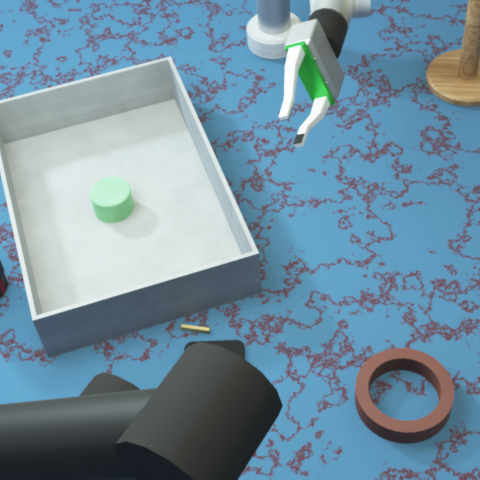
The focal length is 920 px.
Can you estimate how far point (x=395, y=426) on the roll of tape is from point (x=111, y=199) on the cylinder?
458 mm.
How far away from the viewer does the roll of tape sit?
940 mm.
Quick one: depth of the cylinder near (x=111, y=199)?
1157 mm.
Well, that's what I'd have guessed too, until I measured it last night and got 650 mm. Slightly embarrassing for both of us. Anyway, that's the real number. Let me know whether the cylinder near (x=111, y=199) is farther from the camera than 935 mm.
No.
